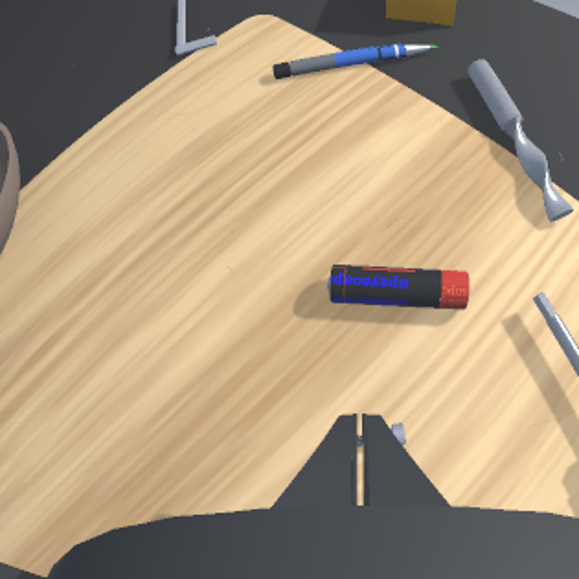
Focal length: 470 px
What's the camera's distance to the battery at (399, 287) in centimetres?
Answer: 16.2
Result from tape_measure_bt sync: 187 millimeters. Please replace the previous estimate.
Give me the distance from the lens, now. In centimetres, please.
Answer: 18.7
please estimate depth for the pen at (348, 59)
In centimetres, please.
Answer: 25.7
